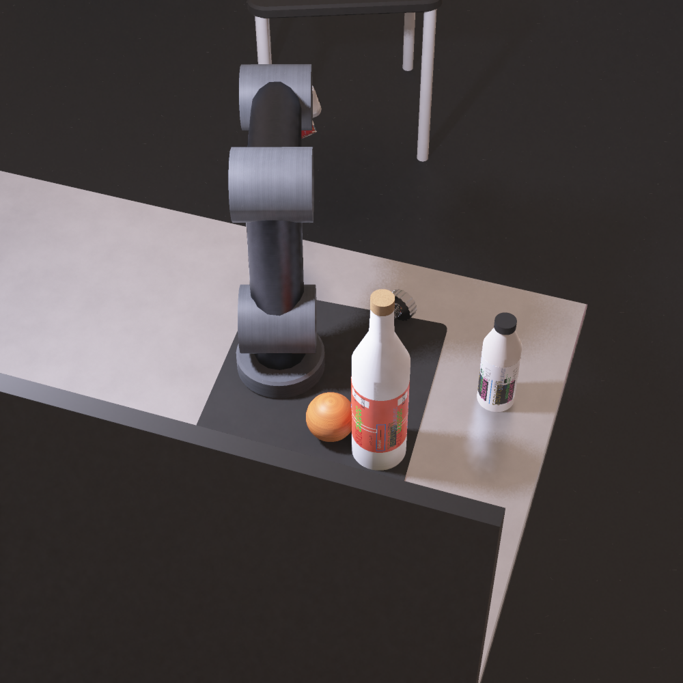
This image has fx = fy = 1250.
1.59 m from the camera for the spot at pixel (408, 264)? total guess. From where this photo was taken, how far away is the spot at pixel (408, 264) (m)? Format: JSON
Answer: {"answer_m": 2}
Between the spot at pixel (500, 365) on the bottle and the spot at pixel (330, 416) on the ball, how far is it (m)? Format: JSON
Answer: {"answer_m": 0.24}
